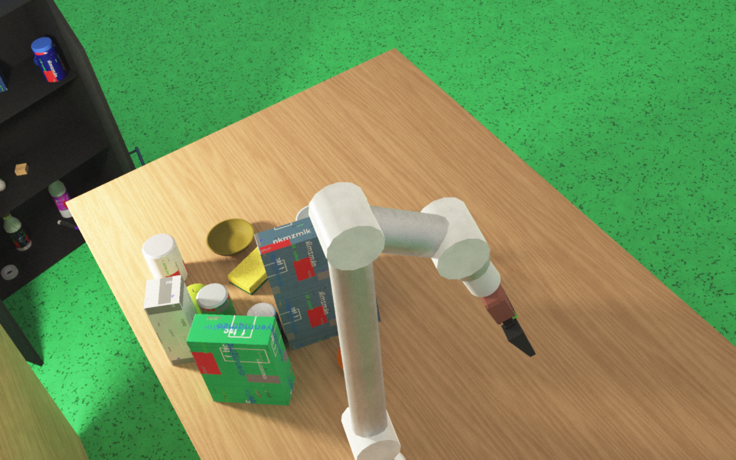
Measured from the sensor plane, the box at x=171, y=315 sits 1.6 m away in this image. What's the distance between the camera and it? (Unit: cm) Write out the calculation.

Depth ≈ 160.0 cm (your figure)
So the depth is 160.0 cm.
